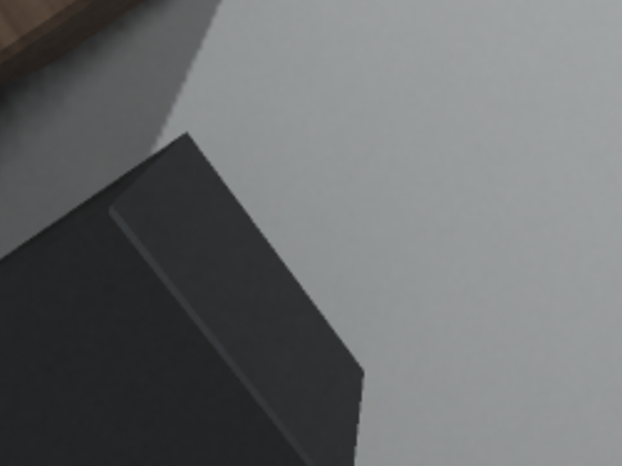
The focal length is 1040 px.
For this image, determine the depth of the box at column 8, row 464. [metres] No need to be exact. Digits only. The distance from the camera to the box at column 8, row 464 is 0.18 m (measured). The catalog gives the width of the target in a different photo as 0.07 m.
0.18

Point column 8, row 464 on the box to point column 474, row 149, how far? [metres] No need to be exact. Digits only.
0.11

